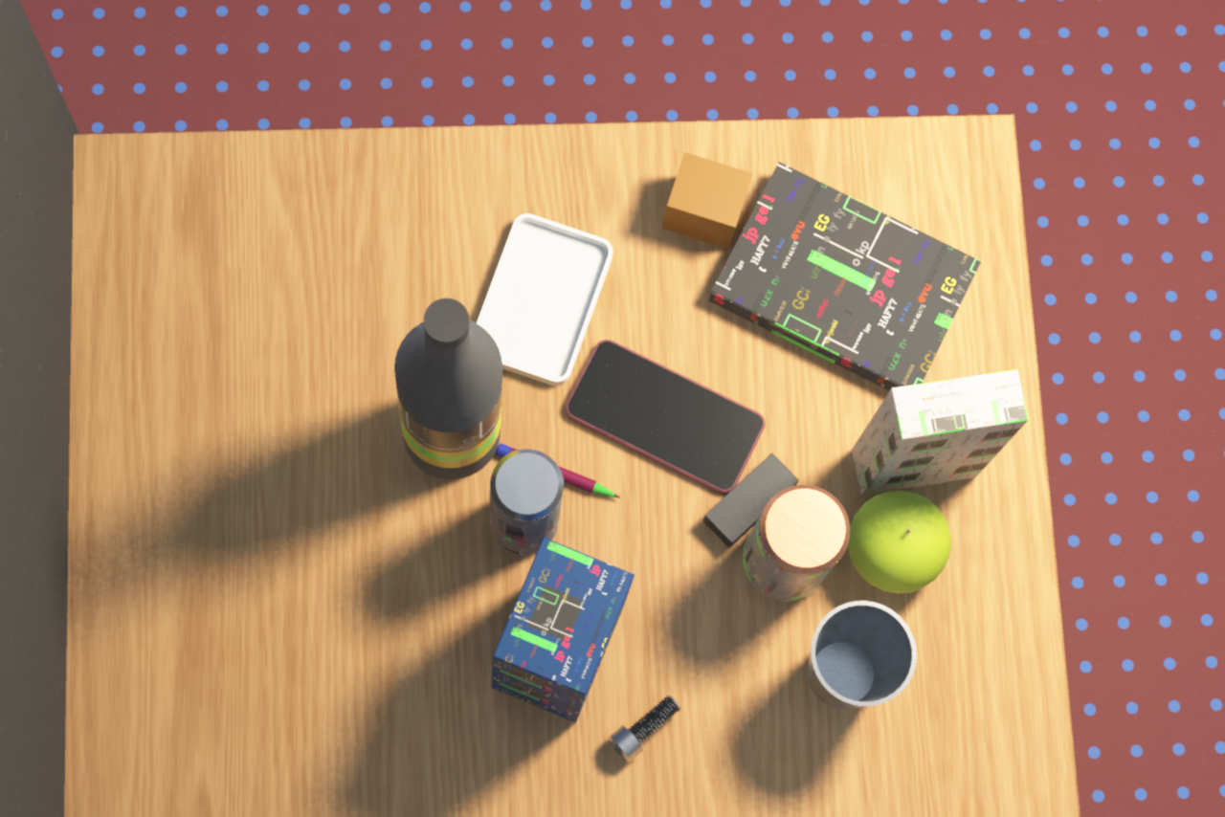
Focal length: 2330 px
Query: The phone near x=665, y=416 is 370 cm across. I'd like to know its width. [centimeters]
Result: It looks closer to 7 cm, so I'd double-check that 370 cm.
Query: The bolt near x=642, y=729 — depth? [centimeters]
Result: Maybe 175 cm.
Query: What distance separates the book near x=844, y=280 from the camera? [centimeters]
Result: Approximately 184 cm.
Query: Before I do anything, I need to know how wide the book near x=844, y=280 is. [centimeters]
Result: Something like 13 cm.
